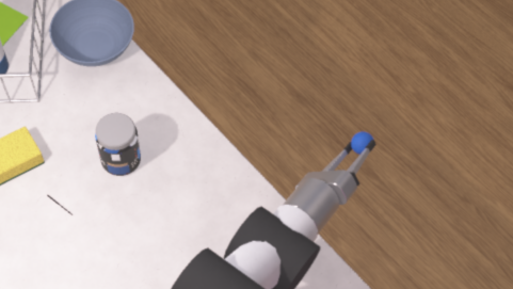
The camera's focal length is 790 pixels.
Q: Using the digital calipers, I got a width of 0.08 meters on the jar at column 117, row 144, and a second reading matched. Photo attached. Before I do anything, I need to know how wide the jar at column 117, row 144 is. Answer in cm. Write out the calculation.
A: Real span = 8.0 cm (your figure)
Answer: 8.0 cm
